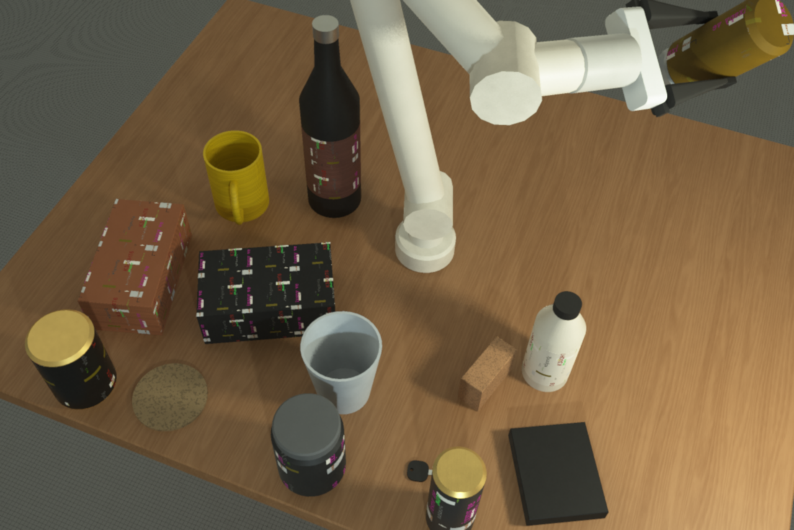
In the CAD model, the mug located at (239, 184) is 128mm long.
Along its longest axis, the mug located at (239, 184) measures 128mm.
